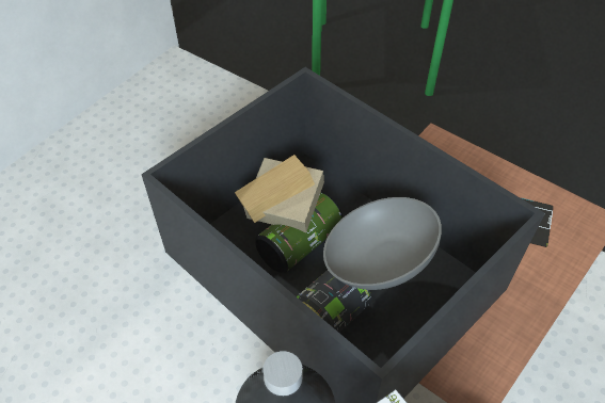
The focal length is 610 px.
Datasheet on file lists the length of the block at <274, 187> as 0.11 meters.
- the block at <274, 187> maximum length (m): 0.11
